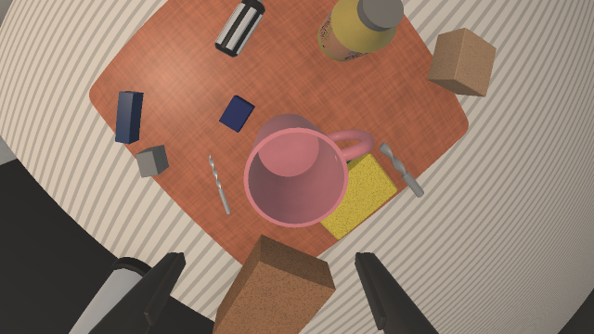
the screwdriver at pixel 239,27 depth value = 23 cm
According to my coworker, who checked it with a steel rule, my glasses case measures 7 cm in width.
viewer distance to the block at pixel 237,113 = 25 cm
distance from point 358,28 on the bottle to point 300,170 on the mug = 17 cm
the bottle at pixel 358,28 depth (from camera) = 17 cm
